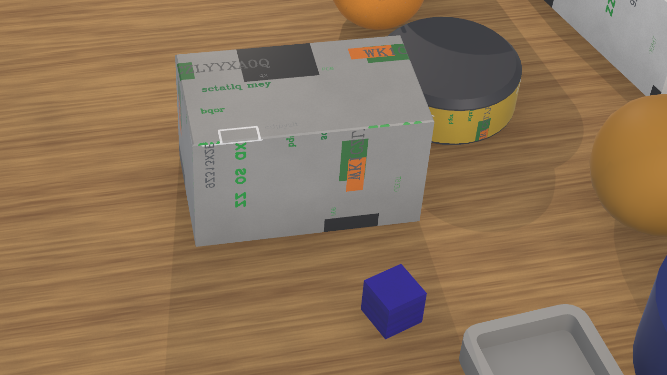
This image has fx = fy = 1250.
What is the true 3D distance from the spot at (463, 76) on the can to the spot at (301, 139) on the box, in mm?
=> I'd say 139 mm.
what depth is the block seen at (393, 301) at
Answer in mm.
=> Looks like 614 mm.
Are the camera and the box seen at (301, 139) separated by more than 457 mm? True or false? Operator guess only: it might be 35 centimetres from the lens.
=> true
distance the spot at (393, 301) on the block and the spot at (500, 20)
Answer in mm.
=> roughly 275 mm
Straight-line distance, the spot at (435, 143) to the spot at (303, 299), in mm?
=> It comes to 143 mm.
